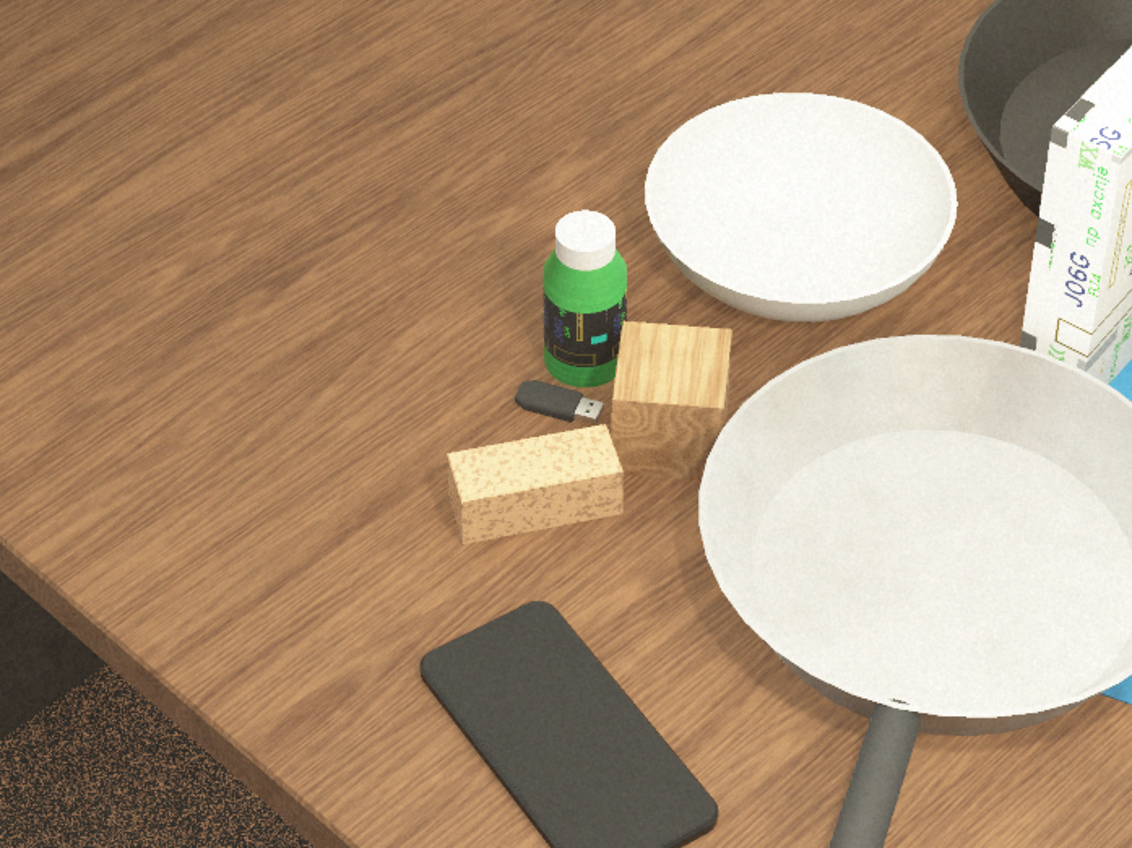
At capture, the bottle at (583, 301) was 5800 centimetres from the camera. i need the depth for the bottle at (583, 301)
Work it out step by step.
5800 centimetres can't be right, so I'll go by the picture.
Physical size: about 4.2 cm
Endpoints: (543, 299), (626, 299)
Size in the image = 626 - 543 = 83 px
Focal length: about 2960 px
Depth = focal length * physical size / size in the image = 2960 * 4.2 / 83 = 149.8 cm
